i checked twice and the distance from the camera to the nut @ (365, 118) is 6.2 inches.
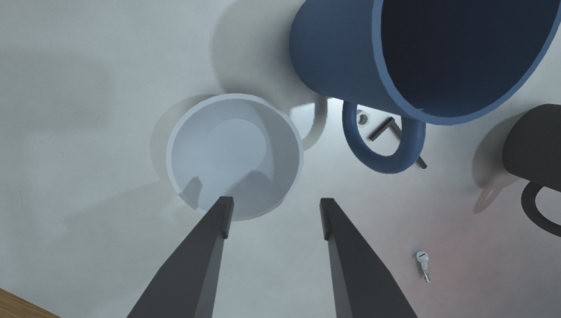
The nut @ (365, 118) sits 6.2 inches from the camera.
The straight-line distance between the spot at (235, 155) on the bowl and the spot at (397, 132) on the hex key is 4.3 inches.
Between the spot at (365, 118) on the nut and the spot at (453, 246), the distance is 6.3 inches.
